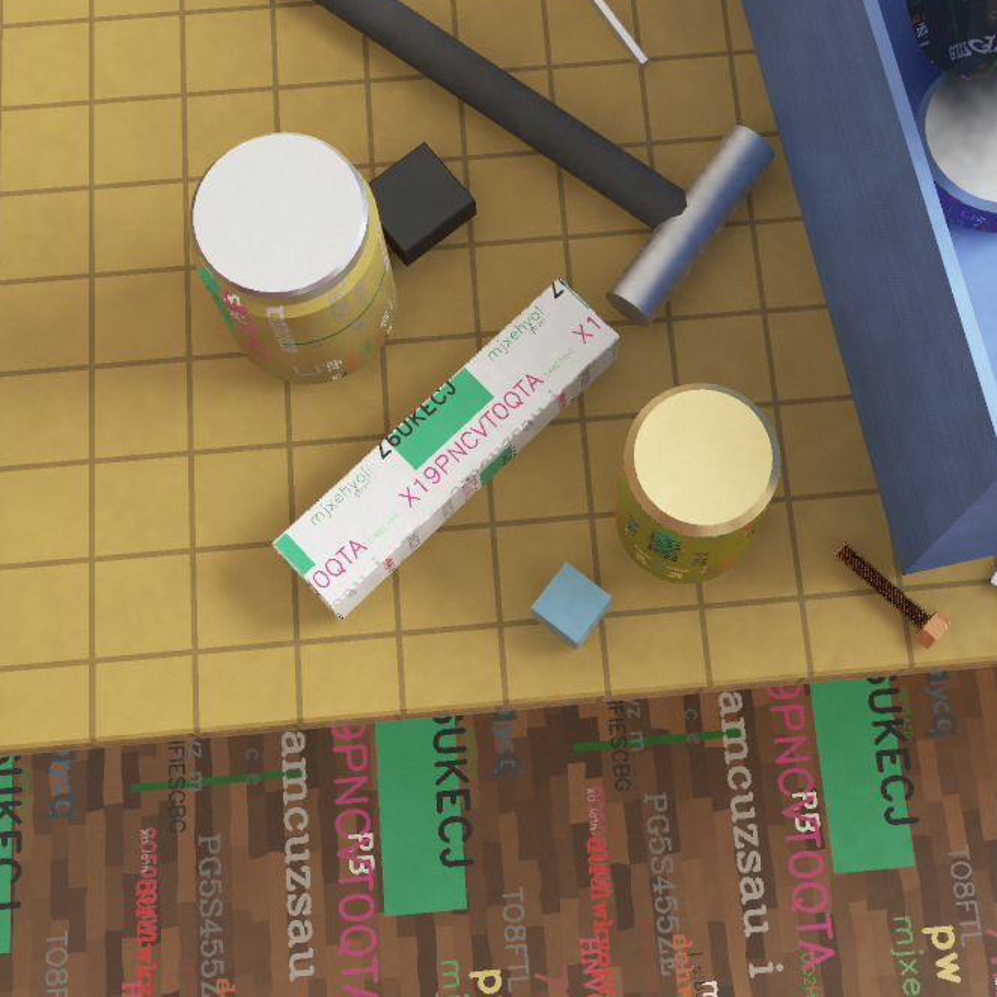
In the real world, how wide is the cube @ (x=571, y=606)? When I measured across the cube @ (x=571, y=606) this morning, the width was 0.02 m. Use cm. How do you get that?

Real size = 2.0 cm, as given
There's nothing to calculate: the width is 2.0 cm.
